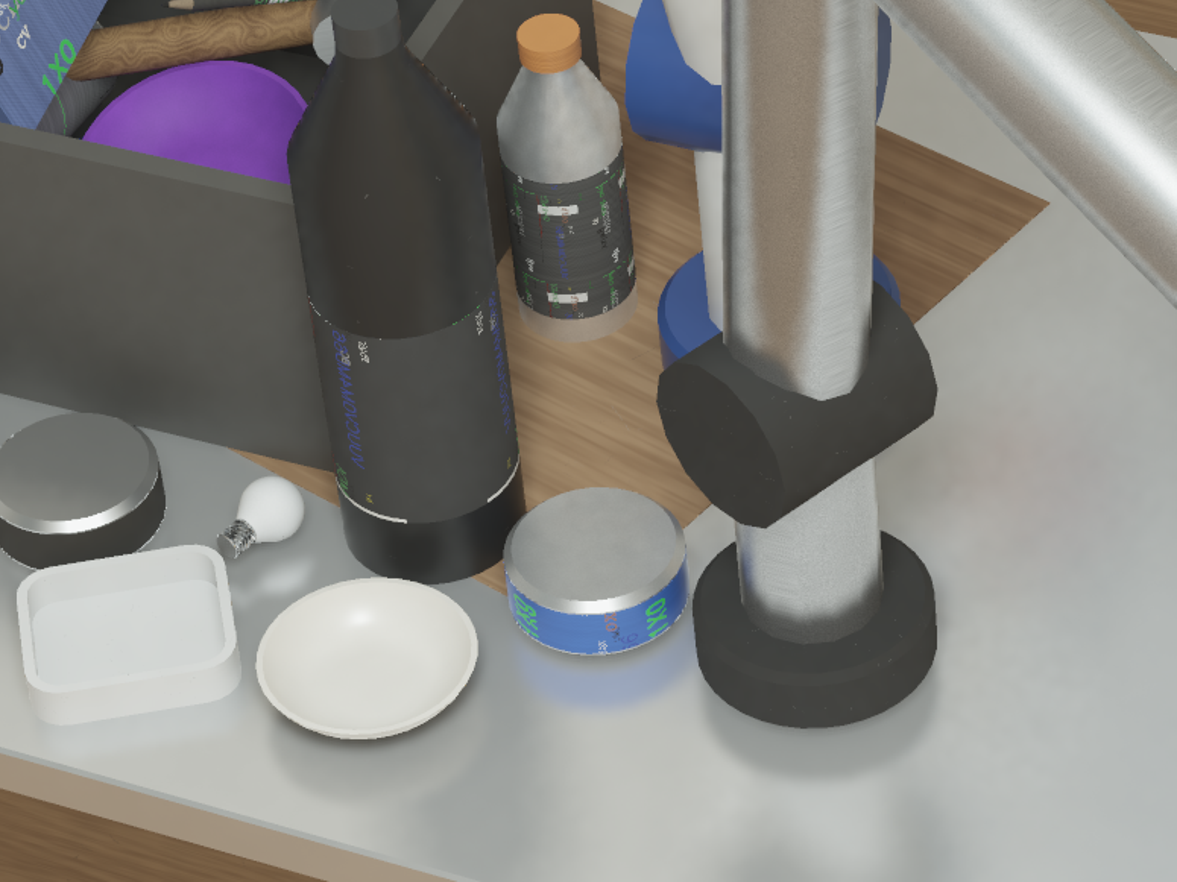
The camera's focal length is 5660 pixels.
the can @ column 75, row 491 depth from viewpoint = 2.7 meters
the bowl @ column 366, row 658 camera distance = 2.6 meters
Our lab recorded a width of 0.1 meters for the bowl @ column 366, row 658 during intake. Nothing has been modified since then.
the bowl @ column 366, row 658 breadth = 0.1 meters
